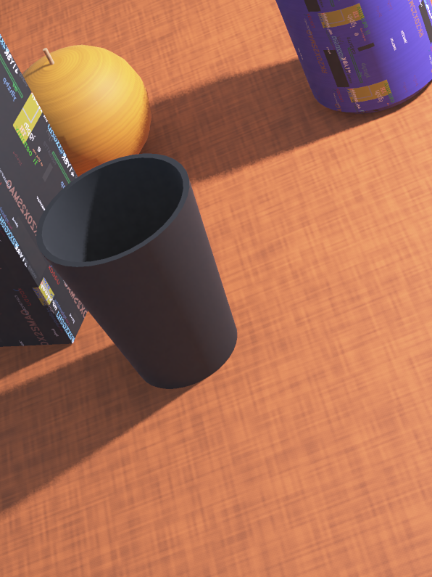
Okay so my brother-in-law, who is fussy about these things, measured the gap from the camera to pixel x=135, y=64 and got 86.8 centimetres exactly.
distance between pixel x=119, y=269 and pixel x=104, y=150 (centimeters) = 17.2
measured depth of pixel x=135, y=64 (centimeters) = 86.8
